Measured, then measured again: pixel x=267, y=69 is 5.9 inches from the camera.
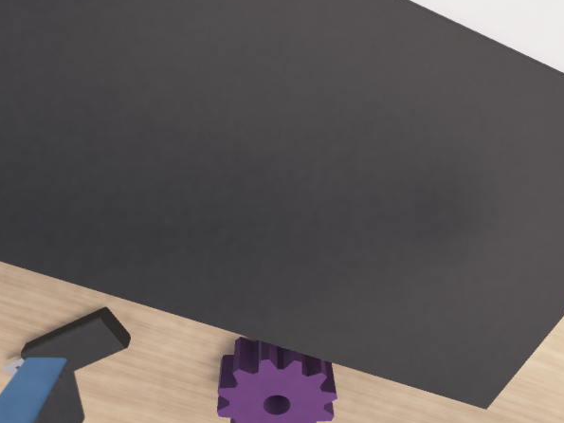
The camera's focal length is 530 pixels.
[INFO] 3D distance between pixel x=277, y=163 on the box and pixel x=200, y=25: 1.8 inches
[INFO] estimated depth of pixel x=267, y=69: 5.9 inches
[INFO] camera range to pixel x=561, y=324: 9.8 inches
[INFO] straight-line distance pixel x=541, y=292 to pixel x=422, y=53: 3.9 inches
